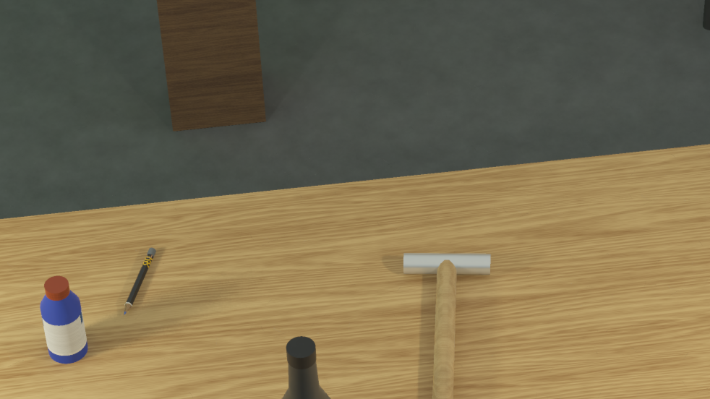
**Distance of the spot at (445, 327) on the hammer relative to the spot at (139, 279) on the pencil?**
0.4 metres

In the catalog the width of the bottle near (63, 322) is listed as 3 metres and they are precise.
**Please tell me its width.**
That 3 metres doesn't fit this picture. I'd estimate 0.05 metres.

